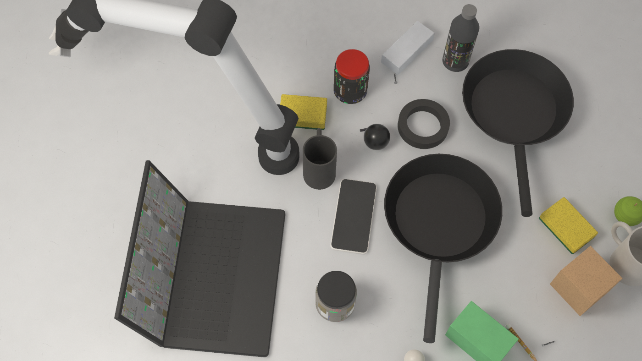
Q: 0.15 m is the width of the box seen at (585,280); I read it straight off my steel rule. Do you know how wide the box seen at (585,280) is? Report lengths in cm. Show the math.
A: Actual span = 15.0 cm (as stated)
Answer: 15.0 cm
